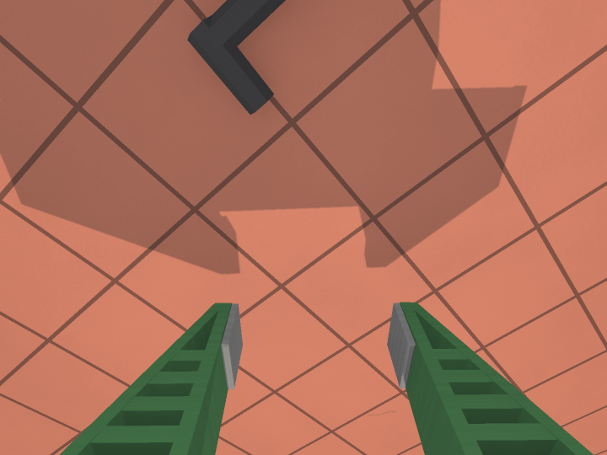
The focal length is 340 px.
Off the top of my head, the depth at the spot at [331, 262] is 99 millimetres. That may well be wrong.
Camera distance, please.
112 millimetres
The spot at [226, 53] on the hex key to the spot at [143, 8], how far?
22 millimetres
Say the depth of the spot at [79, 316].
116 millimetres
